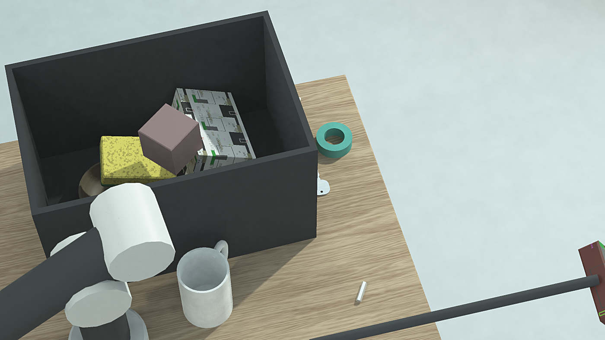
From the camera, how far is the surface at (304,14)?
About 3 m.
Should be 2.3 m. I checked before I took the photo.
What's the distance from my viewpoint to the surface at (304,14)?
2.3 m.
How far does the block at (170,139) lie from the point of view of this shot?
About 1.2 m.
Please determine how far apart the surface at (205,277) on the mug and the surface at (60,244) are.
About 0.2 m.
